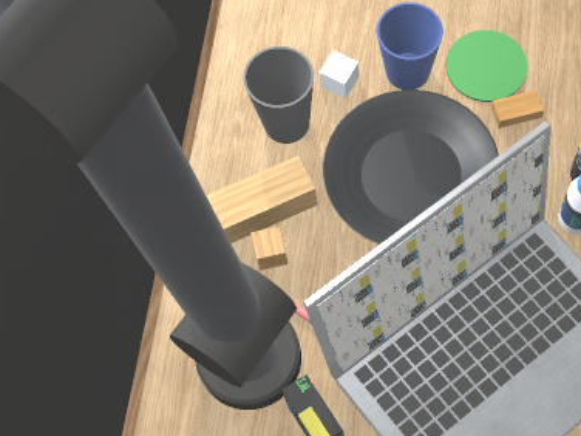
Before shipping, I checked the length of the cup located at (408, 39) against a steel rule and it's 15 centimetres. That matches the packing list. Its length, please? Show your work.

True size = 15.0 cm (given)
No estimate is needed, so the answer is 15.0 cm.
